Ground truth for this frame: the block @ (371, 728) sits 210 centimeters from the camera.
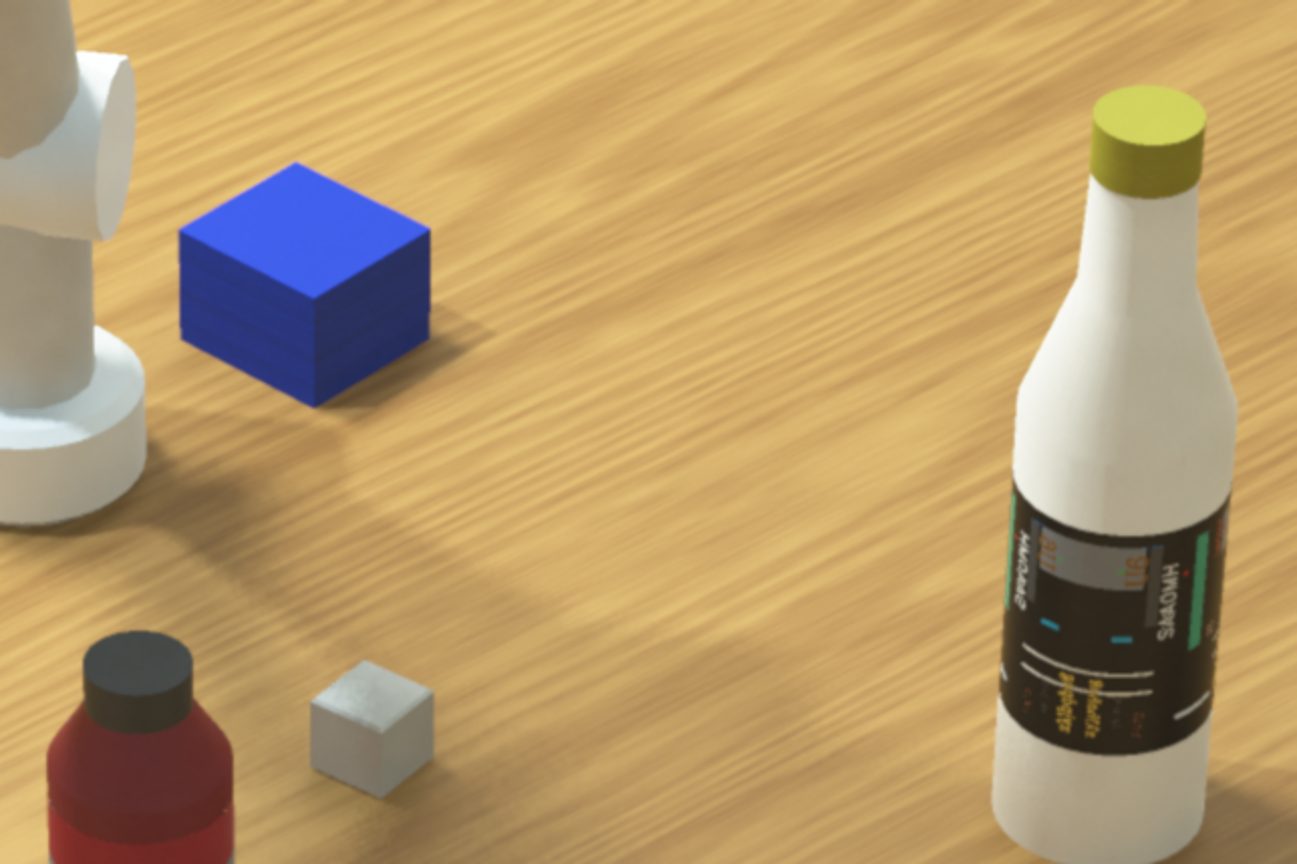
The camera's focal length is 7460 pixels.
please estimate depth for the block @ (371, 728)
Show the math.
Depth = 210.0 cm (your figure)
So the depth is 210.0 cm.
